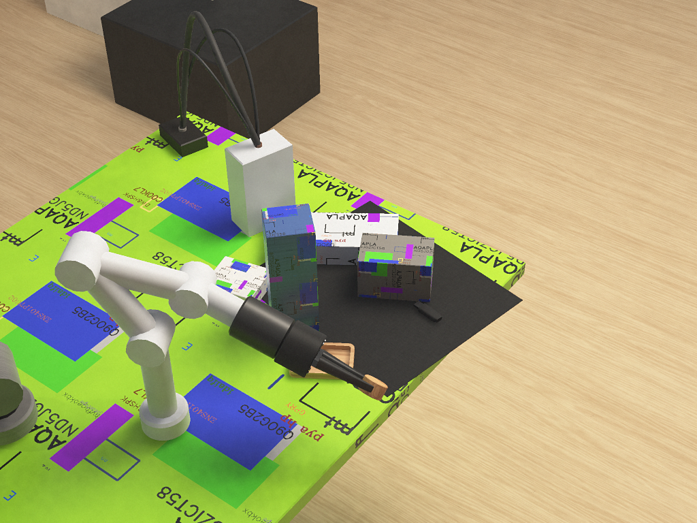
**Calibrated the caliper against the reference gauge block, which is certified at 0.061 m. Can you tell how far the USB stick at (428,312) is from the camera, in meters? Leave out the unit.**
1.81

